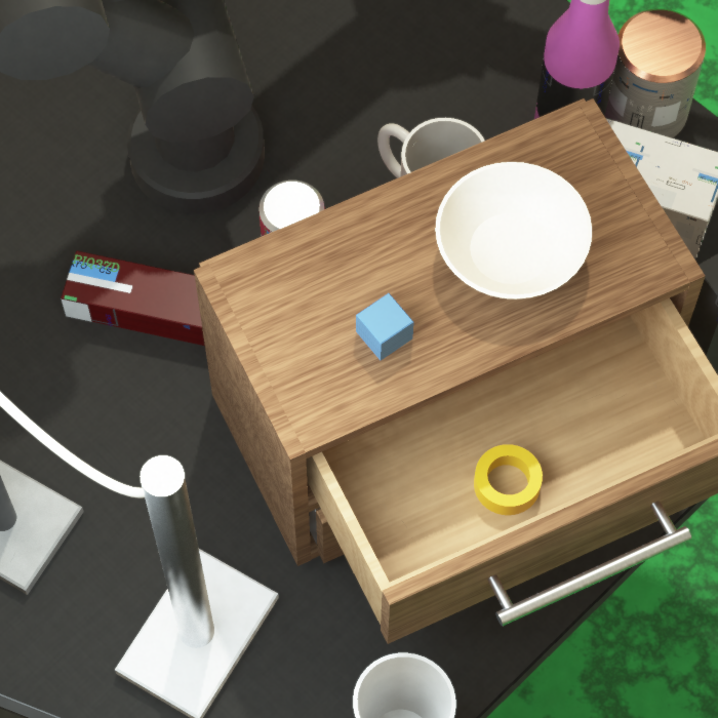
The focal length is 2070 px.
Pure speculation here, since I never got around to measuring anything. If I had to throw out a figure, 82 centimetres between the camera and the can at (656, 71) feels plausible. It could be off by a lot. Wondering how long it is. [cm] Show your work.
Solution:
Distance from the camera ≈ 177.1 cm
Edges: (638, 127), (671, 11)
Apparent size = √((671 - 638)² + (127 - 11)²) = 121 px
True size = distance from the camera · apparent size / focal length = 177.1 · 121 / 2070 = 10.4 cm
